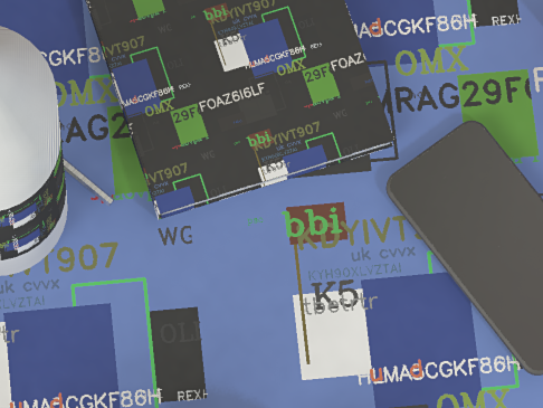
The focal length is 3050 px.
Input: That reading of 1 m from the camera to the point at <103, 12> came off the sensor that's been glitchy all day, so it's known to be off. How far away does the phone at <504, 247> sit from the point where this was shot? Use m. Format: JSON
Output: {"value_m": 1.89}
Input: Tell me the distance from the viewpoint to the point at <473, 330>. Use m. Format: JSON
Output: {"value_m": 1.88}
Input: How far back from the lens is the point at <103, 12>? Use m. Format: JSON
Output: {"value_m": 1.91}
